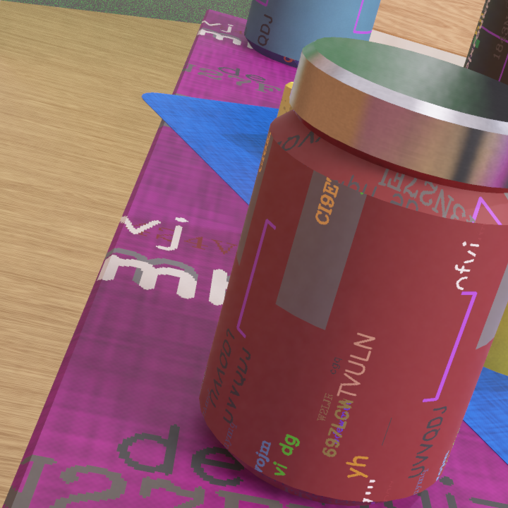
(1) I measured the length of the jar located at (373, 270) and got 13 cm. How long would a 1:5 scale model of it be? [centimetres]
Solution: 2.6 cm
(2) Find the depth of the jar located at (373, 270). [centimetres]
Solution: 24.2 cm
